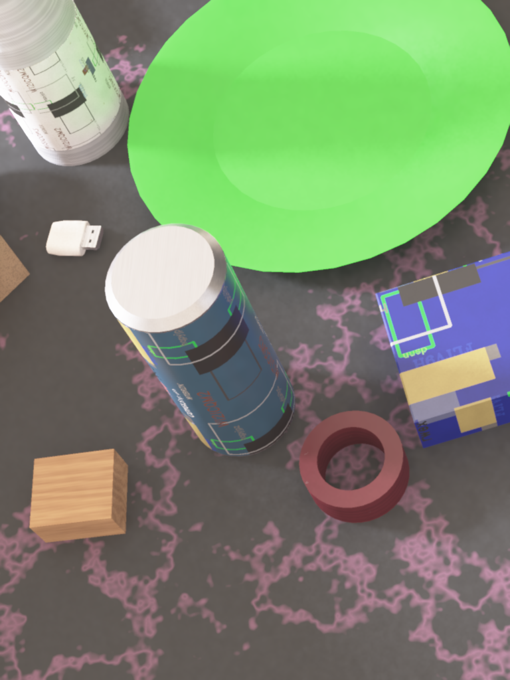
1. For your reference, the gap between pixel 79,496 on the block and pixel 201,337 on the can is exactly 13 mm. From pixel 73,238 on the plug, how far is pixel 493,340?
24.8 cm
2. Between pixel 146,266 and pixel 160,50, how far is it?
25.9 cm
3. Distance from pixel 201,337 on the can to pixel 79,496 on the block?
It looks closer to 13.3 cm, so I'd double-check that 13 mm.
